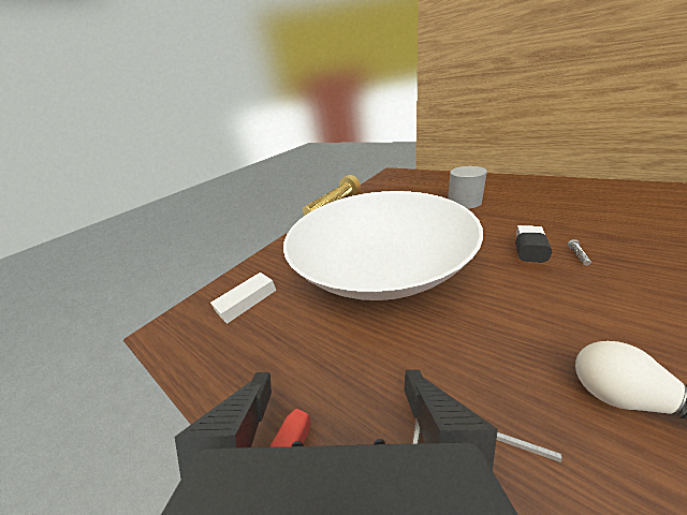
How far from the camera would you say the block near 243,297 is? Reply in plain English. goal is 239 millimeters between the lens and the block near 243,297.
Around 249 millimeters.
